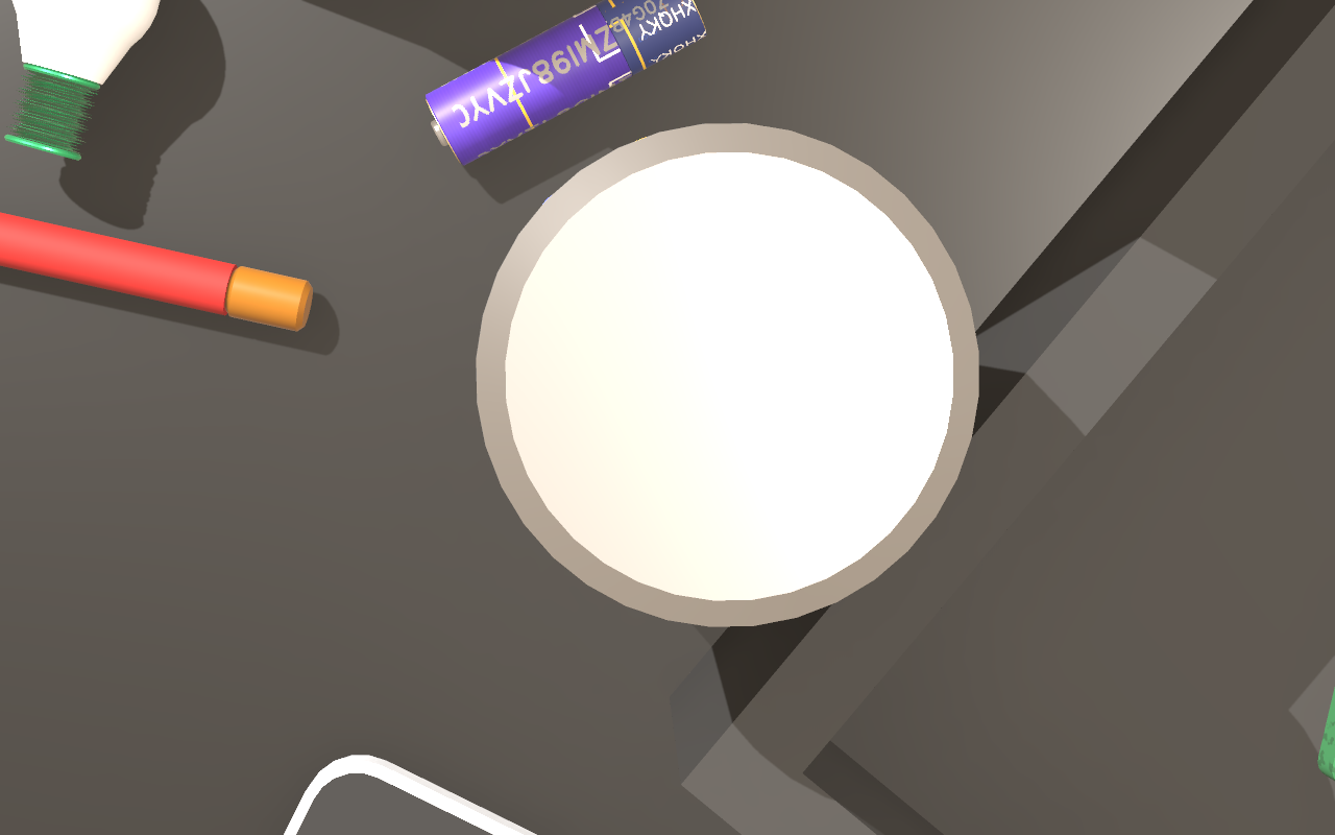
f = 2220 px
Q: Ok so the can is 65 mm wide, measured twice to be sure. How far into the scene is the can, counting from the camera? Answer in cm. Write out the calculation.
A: Actual size ~ 6.5 cm (as stated)
Edges: (512, 503), (943, 245)
Size in pixels = sqrt((943 - 512)**2 + (503 - 245)**2) = 502 px
Distance from the camera = focal length * actual size / size in pixels = 2220 * 6.5 / 502 = 28.7 cm
